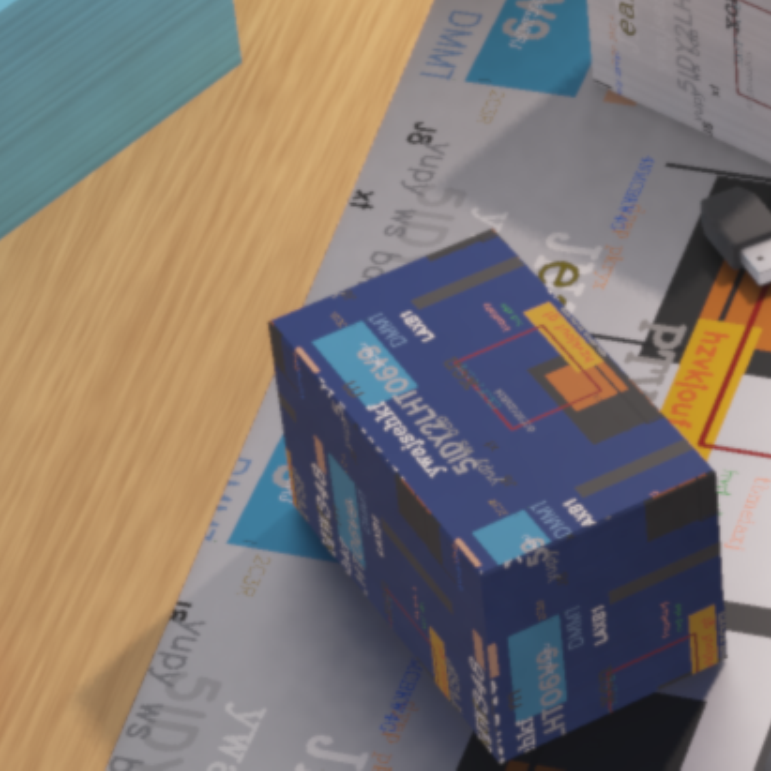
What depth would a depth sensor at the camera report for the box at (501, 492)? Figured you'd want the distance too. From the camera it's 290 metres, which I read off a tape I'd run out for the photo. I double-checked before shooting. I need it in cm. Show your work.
290 metres can't be right, so I'll go by the picture.
Real size ≈ 13.5 cm
Endpoints: (345, 289), (663, 686)
Size in the image = √((663 - 345)² + (686 - 289)²) = 509 px
Focal length ≈ 4600 px
Depth = focal length × real size / size in the image = 4600 × 13.5 / 509 = 122.0 cm
